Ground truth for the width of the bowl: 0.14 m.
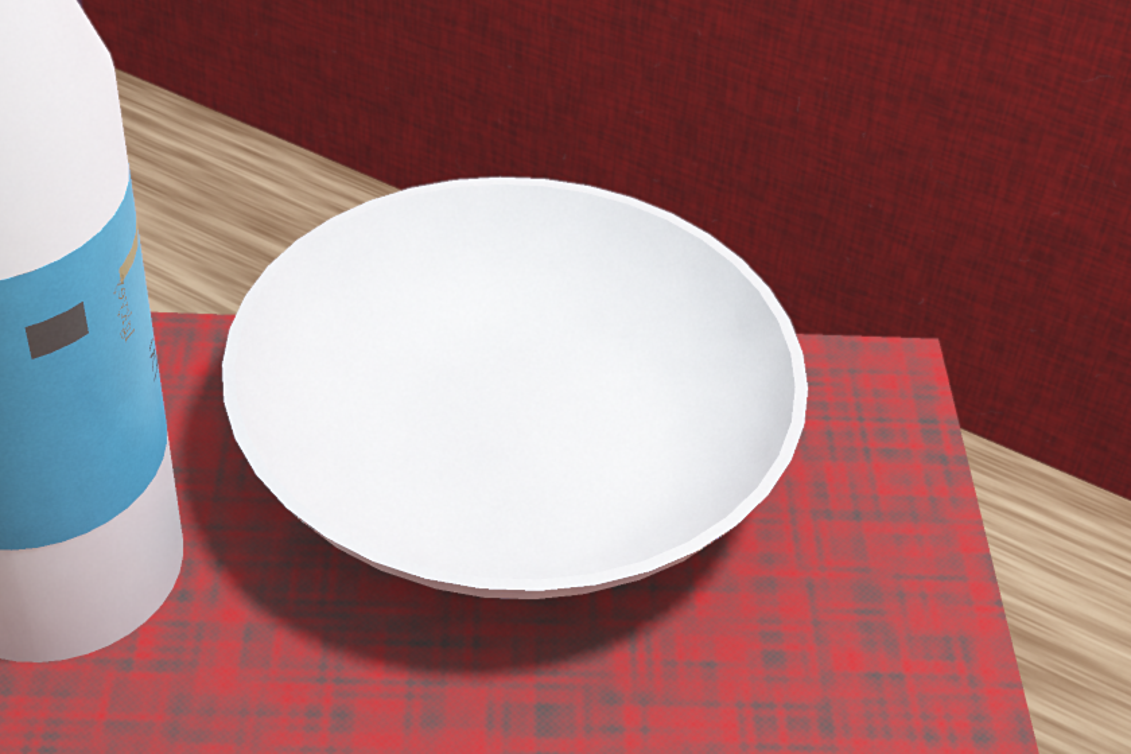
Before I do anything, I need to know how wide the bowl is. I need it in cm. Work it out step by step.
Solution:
Actual size = 14.0 cm (your figure)
Answer: 14.0 cm
